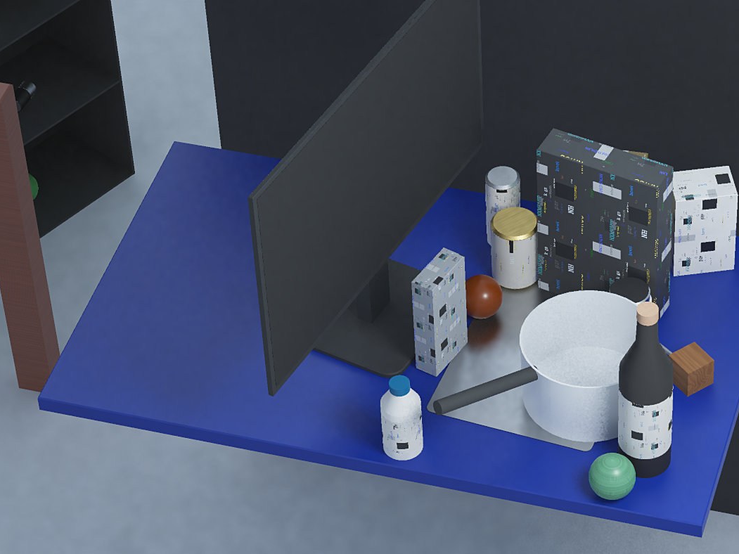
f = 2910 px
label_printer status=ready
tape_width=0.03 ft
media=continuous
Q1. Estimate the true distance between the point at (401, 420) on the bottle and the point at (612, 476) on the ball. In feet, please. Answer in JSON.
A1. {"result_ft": 1}

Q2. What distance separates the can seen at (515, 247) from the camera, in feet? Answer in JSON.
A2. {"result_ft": 14.4}

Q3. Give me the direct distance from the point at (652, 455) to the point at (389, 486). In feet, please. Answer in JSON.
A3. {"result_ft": 4.3}

